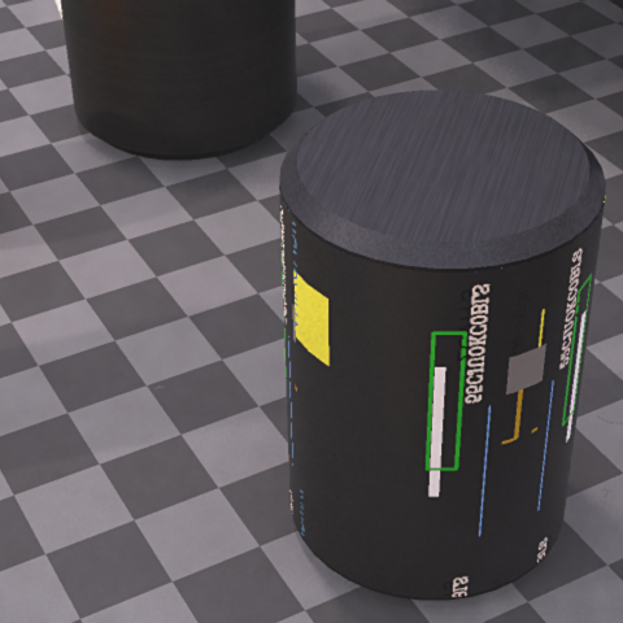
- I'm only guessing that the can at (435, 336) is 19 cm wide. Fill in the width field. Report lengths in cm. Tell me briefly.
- Roughly 7 cm.
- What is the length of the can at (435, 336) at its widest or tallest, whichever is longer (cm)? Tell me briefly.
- Probably 12.6 cm.
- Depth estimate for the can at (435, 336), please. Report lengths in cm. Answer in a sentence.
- It's roughly 30.5 cm from the lens.
